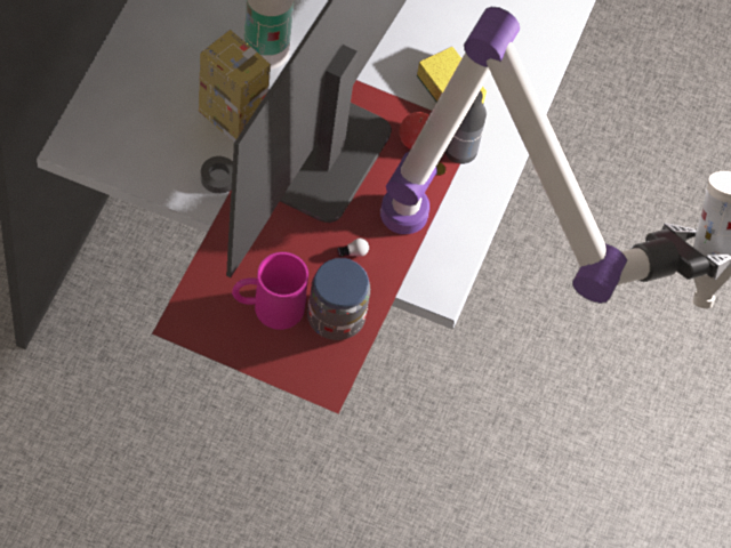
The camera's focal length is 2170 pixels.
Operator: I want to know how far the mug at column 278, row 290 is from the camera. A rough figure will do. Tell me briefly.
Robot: 11 feet.
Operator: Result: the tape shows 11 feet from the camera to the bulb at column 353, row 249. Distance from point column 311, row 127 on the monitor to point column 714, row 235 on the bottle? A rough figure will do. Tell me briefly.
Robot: 2 feet
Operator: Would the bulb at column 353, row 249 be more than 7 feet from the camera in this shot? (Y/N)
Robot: Y
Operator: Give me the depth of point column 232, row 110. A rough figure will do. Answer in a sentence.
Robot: The camera is 11 feet from point column 232, row 110.
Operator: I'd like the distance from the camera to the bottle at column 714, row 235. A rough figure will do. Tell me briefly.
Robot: Depth: 10 feet.
